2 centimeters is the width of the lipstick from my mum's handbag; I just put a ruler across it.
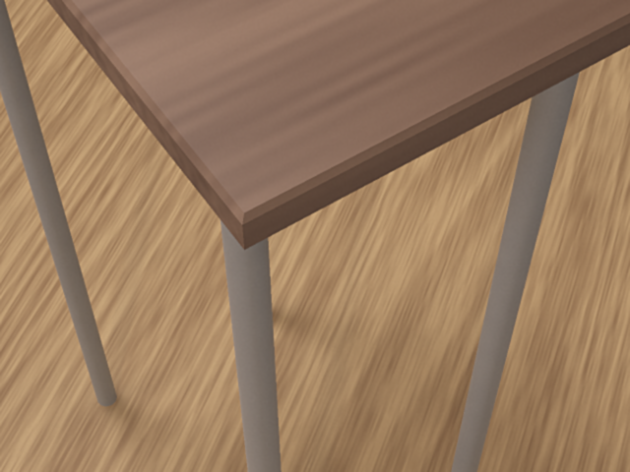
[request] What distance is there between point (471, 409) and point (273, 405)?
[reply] 10 centimeters
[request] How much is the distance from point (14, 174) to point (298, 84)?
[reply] 37 centimeters
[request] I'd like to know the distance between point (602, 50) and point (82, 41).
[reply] 9 centimeters
